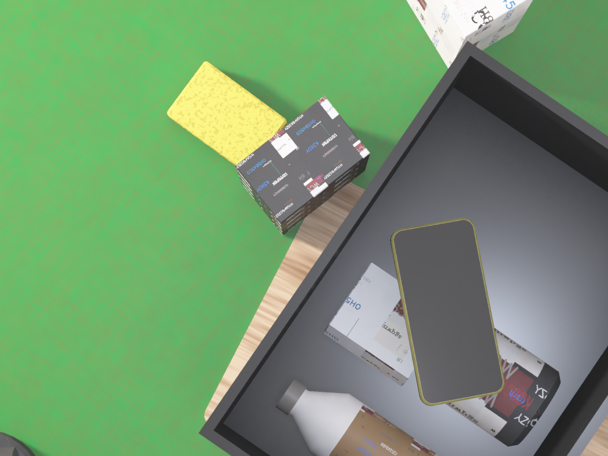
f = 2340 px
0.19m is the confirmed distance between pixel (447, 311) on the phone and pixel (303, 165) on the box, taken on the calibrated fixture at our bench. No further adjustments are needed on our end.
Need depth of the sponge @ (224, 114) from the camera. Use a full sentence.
The sponge @ (224, 114) sits 2.07m from the camera.
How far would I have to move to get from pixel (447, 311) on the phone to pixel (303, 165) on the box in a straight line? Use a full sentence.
In the real scene, pixel (447, 311) on the phone and pixel (303, 165) on the box are separated by 0.19m, point to point.
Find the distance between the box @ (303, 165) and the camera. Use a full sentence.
The range from the camera to the box @ (303, 165) is 1.92m.
